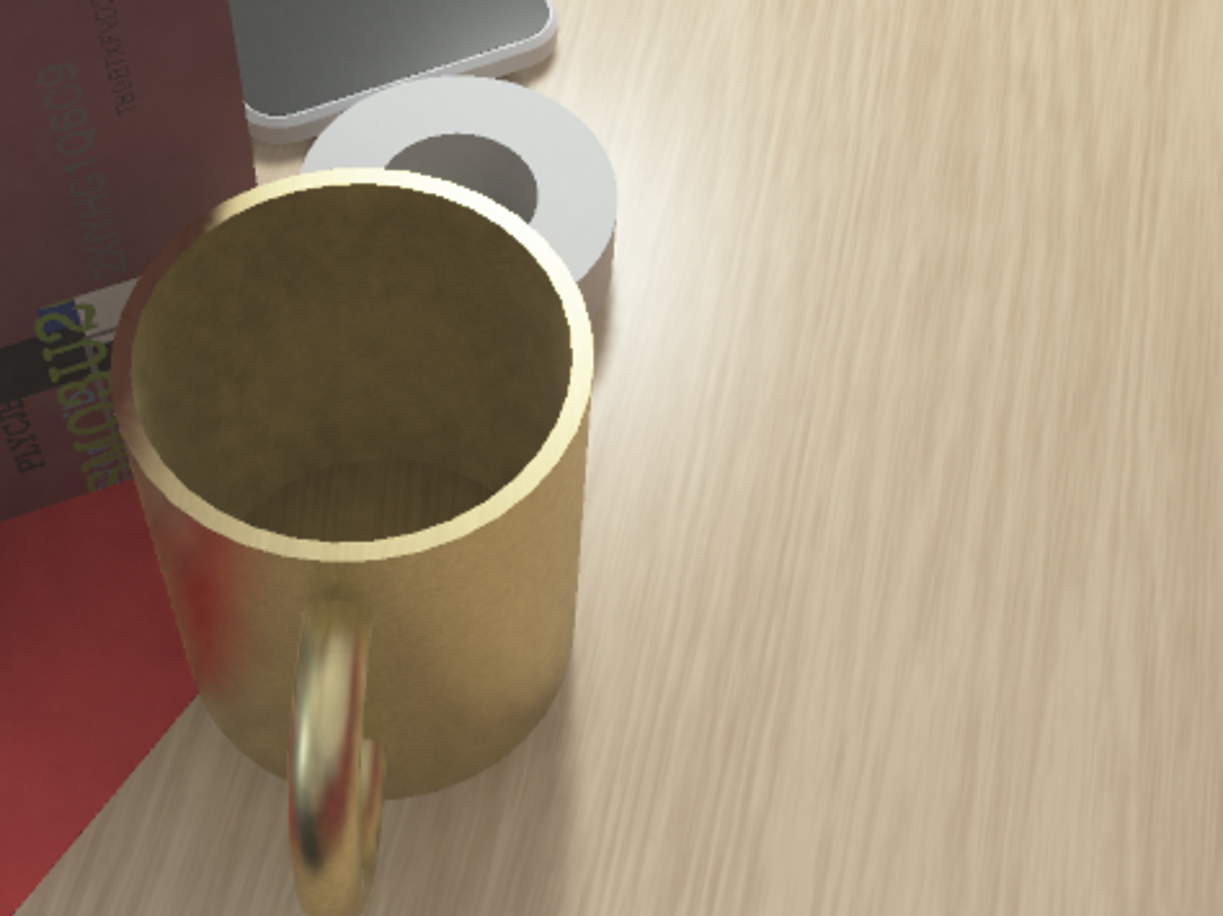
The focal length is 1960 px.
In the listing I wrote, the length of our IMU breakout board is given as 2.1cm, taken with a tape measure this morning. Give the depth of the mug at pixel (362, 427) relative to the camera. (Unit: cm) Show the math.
Actual size ≈ 10.6 cm
Opposite edges: (295, 175), (471, 774)
Size in the image = √((471 − 295)² + (774 − 175)²) = 624 px
Distance from the camera = focal length × actual size / size in the image = 1960 × 10.6 / 624 = 33.3 cm
